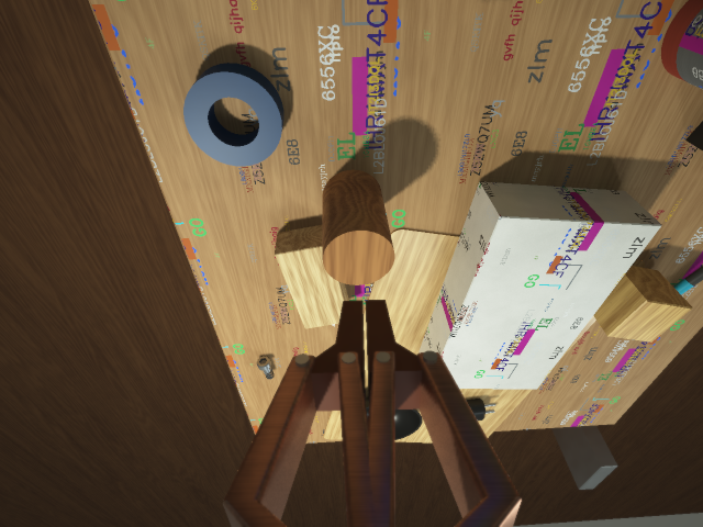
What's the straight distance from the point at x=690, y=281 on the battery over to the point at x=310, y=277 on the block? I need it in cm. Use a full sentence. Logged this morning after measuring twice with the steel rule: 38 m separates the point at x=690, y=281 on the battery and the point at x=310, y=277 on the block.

Roughly 38 centimetres. The 38 m figure must have the wrong number or unit.

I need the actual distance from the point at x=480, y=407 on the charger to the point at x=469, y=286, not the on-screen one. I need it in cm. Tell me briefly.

Approximately 27.5 centimetres.

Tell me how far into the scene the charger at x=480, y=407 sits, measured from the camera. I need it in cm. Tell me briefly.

I'd say 52.1 centimetres.

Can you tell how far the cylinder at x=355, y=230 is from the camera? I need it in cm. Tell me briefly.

Close to 24.4 centimetres.

